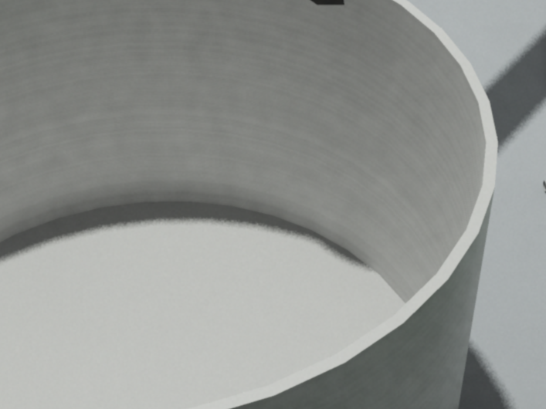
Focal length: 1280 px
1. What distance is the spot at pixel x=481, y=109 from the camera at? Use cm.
33.7 centimeters
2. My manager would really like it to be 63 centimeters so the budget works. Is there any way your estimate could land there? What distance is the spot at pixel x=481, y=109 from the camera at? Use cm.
33.7 centimeters
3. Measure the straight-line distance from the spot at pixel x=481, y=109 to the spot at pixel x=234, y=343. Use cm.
13.2 centimeters
